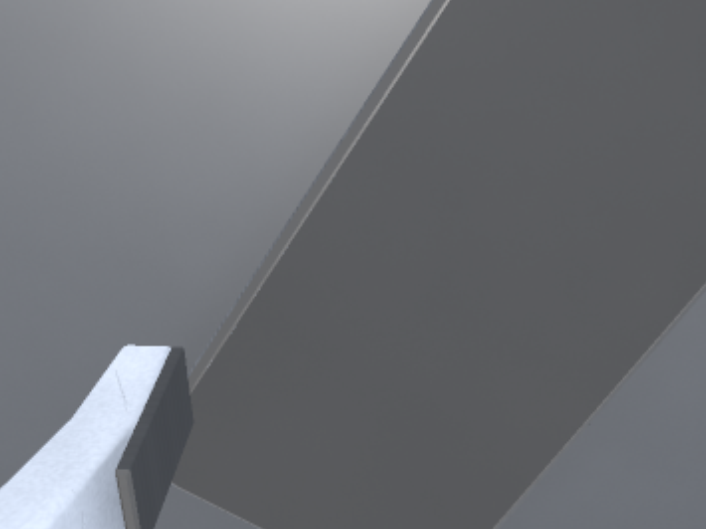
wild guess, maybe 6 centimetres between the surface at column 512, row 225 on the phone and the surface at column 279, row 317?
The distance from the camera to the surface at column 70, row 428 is 15 centimetres.
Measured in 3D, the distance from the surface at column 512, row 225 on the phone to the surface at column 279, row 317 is 5 centimetres.
